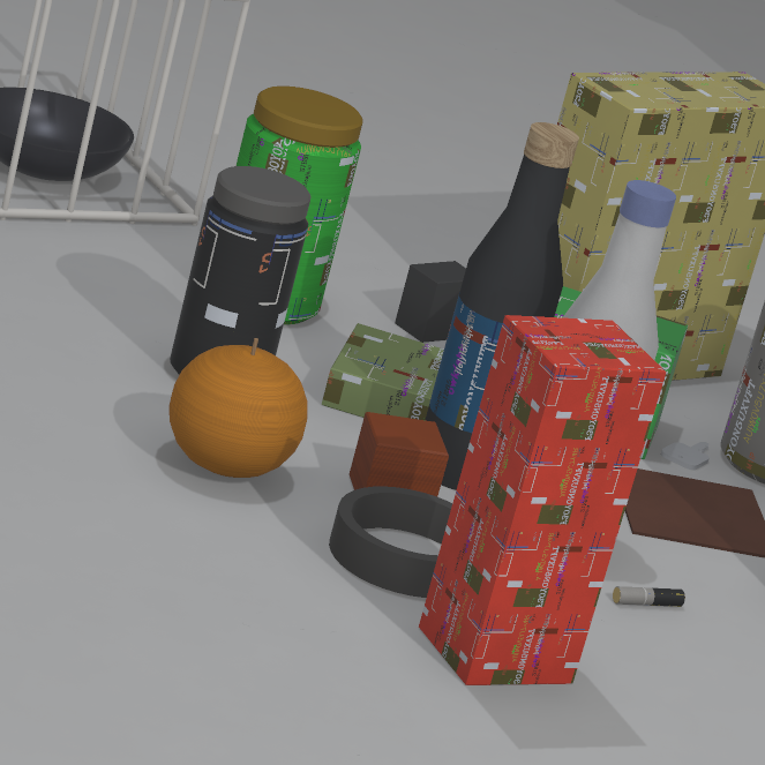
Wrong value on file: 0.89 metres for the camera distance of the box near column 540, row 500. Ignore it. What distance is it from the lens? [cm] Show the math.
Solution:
True span: about 9.2 cm
Edge pixels: (460, 481), (620, 525)
Span in the image = sqrt((620 - 460)^2 + (525 - 481)^2) = 166 px
Focal length: about 3370 px
Depth = focal length * true span / span in the image = 3370 * 9.2 / 166 = 186.8 cm
